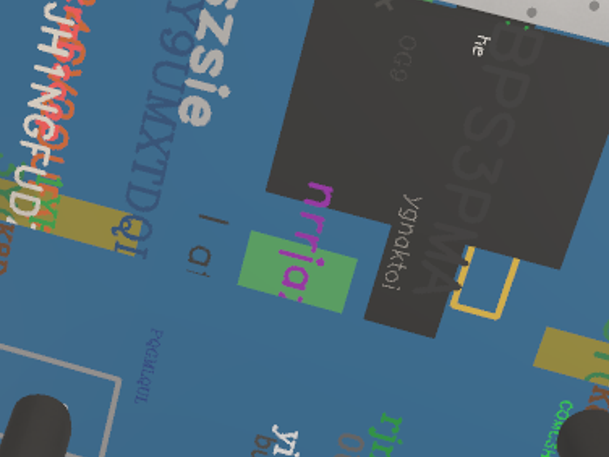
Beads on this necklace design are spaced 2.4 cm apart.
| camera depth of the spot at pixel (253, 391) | 25.6 cm |
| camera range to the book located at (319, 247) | 24.6 cm |
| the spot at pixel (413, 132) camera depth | 23.7 cm |
